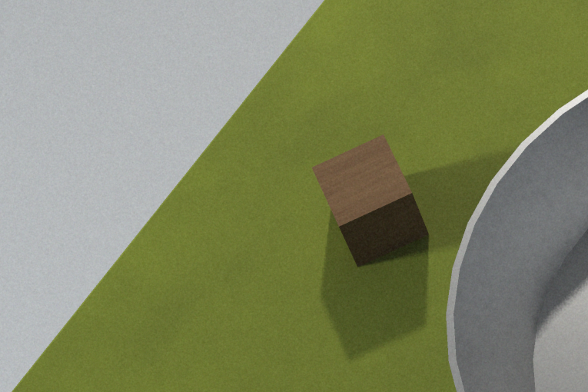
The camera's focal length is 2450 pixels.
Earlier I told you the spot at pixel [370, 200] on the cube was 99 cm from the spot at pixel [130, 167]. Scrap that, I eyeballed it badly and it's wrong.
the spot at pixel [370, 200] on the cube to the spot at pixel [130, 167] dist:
101.5 cm
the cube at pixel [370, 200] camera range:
100.5 cm
